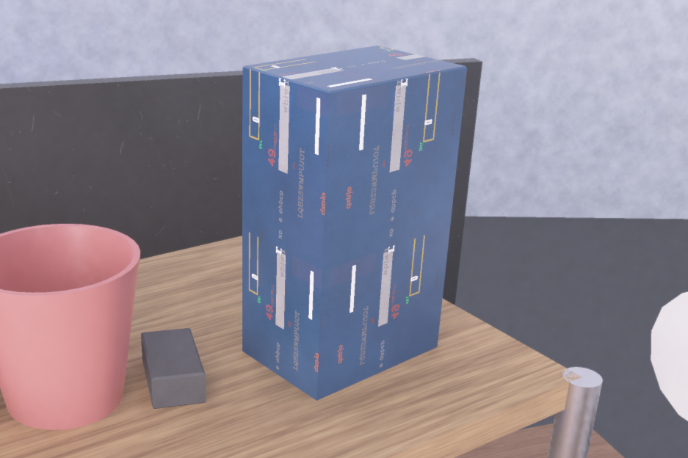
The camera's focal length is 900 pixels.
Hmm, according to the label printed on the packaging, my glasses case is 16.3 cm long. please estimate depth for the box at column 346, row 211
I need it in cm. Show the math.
Real size ≈ 17.3 cm
Edges: (354, 49), (354, 383)
Size in pixels = 383 − 49 = 334 px
Depth = focal length × real size / size in pixels = 900 × 17.3 / 334 = 46.6 cm
